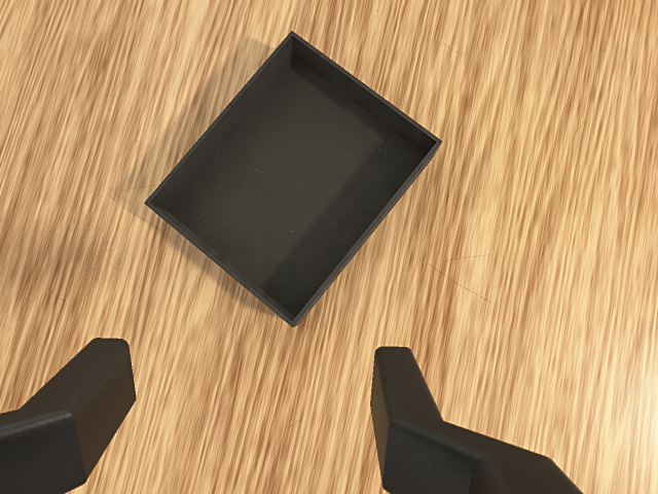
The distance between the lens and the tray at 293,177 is 9.5 inches.
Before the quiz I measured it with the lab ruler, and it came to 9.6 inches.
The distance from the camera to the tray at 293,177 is 9.6 inches.
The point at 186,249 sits 9.6 inches from the camera.
